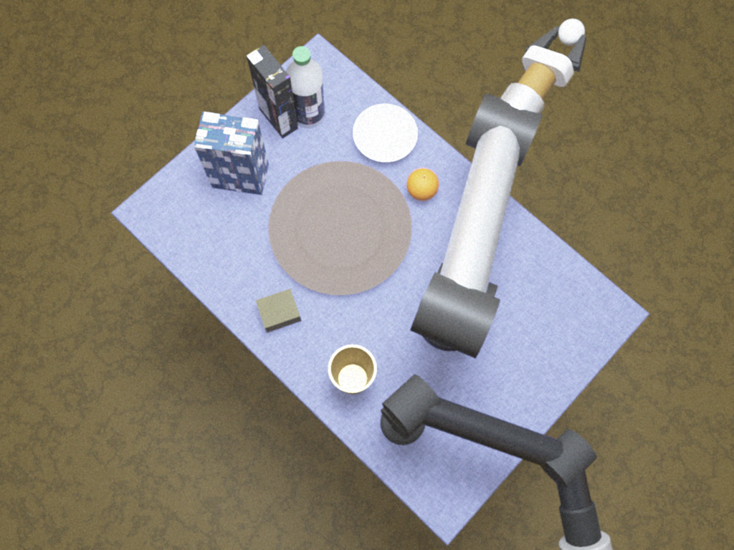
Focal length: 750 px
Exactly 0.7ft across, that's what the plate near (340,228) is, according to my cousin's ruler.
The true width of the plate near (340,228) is 0.7ft.
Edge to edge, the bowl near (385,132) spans 0.3ft.
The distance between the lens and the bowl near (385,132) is 3.9ft.
